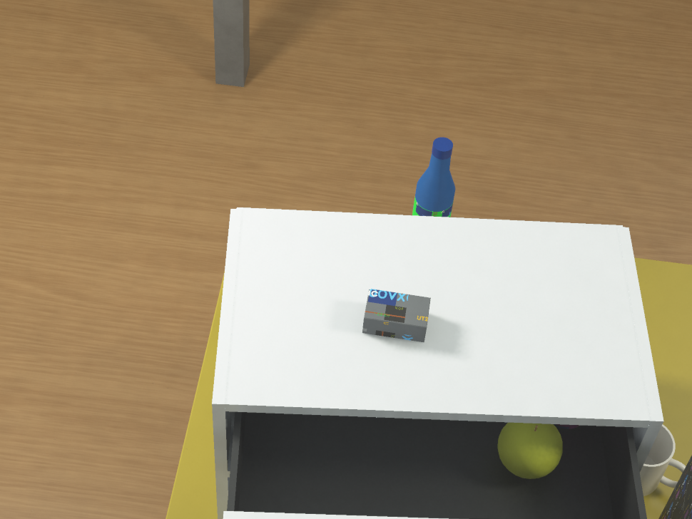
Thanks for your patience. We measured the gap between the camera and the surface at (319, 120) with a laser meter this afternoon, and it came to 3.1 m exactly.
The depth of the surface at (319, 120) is 3.1 m.
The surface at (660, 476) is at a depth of 1.71 m.
